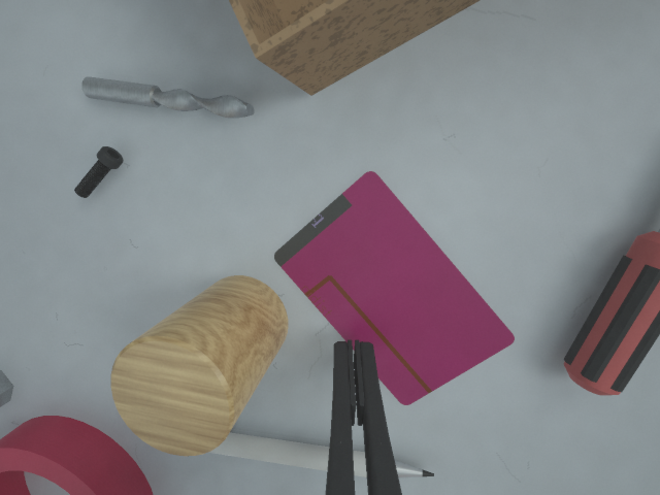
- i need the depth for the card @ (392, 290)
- 14.7 cm
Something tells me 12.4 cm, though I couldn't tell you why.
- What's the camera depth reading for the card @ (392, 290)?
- 14.7 cm
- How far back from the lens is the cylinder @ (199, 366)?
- 10.2 cm
